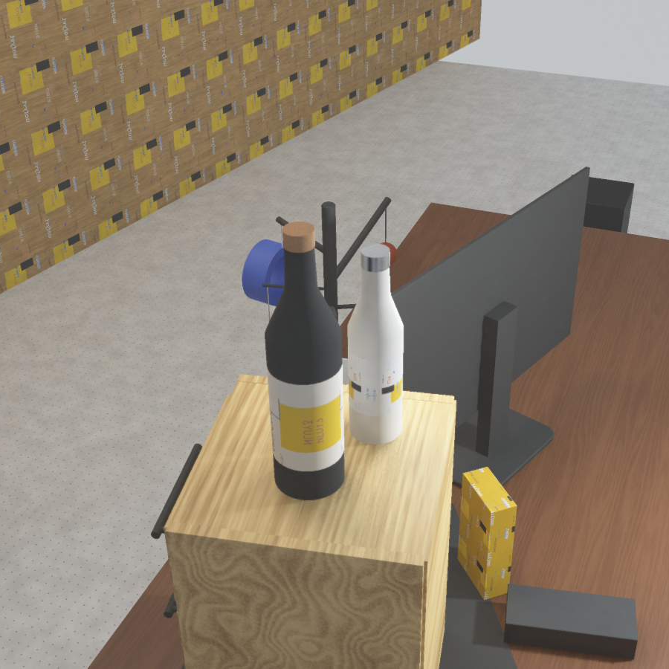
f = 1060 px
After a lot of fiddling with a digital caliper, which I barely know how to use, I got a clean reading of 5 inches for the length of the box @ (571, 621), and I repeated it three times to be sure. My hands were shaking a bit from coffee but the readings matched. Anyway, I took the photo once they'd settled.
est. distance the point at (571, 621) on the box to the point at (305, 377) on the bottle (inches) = 18
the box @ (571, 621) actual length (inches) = 5
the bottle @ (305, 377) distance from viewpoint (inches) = 30
